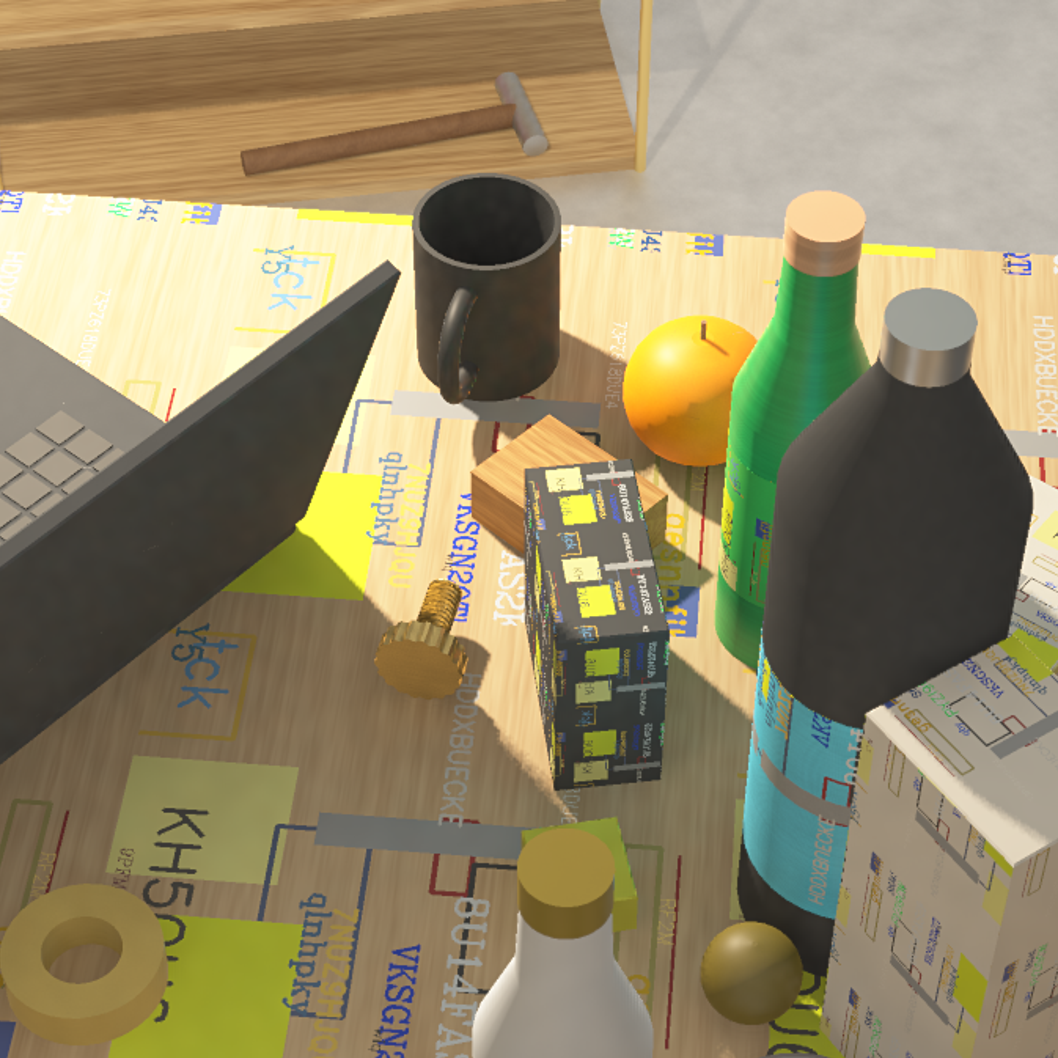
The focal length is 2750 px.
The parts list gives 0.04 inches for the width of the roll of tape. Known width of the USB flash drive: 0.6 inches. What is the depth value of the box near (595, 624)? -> 42.8 inches
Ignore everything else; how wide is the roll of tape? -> It looks closer to 2.5 inches, so I'd double-check that 0.04 inches.
